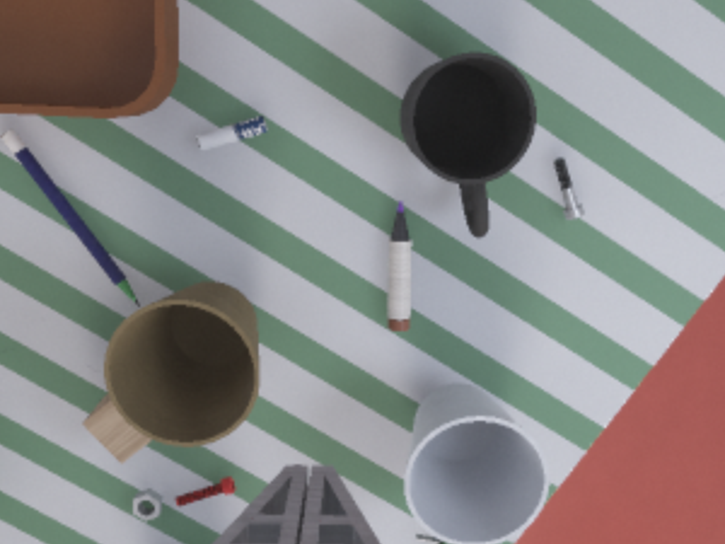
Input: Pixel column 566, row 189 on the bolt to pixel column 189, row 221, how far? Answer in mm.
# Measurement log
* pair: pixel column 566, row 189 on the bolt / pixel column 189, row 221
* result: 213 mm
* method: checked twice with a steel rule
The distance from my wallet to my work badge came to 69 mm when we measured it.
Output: 213
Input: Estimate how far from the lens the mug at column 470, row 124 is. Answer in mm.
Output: 438
